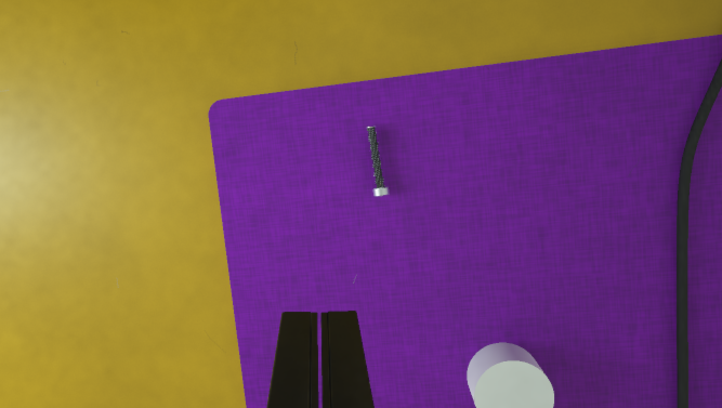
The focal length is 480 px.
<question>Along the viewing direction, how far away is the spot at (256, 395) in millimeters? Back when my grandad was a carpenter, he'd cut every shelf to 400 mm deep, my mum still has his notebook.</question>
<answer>Estimated at 308 mm.</answer>
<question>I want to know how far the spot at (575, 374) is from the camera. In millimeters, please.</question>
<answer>About 296 mm.</answer>
